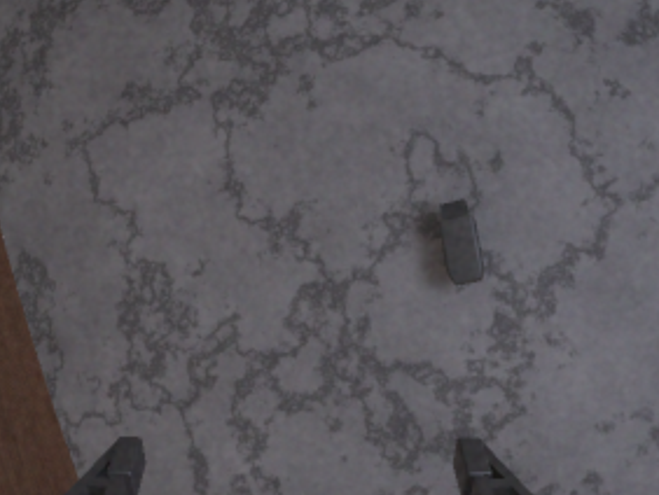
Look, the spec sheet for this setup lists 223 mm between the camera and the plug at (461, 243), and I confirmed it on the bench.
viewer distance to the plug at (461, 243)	223 mm.
